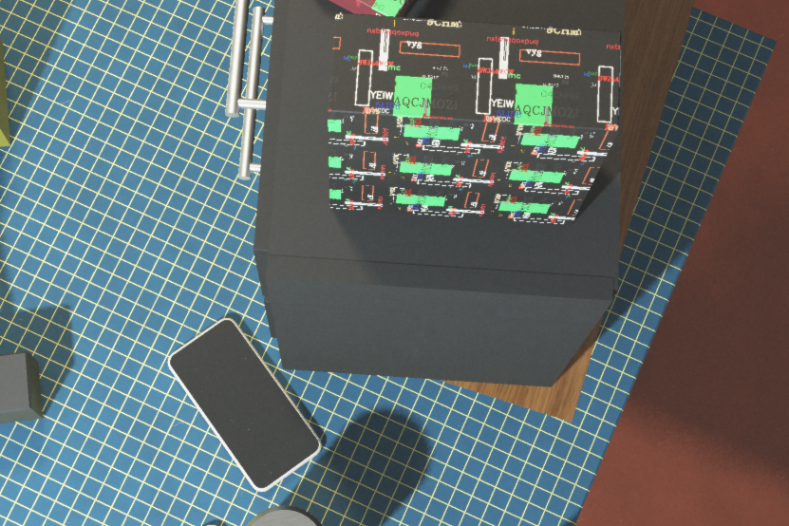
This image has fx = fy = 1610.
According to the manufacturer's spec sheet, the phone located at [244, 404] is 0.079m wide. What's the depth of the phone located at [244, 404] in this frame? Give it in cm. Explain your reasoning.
True size = 7.9 cm (given)
Endpoints: (211, 428), (277, 380)
Size in the image = √((277 − 211)² + (428 − 380)²) = 82 px
Depth = focal length × true size ÷ size in the image = 1610 × 7.9 ÷ 82 = 155.1 cm
